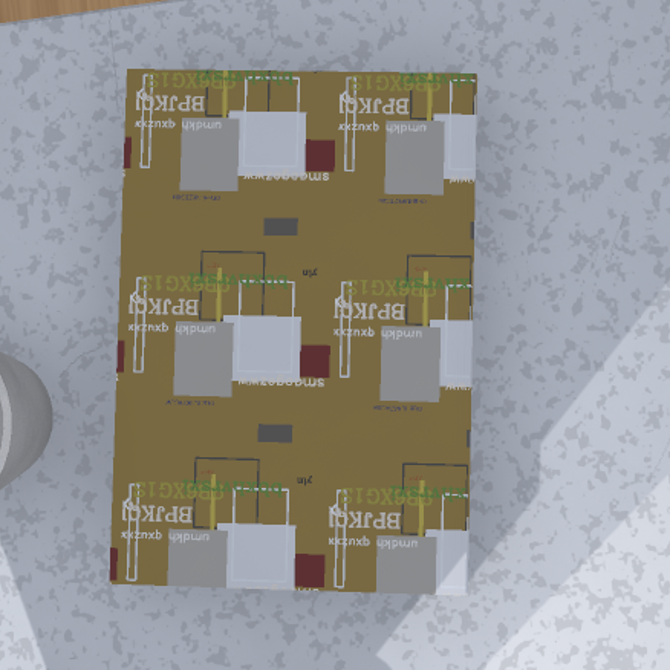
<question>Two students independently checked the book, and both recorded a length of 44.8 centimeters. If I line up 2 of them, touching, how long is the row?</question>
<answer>It works out to 89.6 centimeters.</answer>
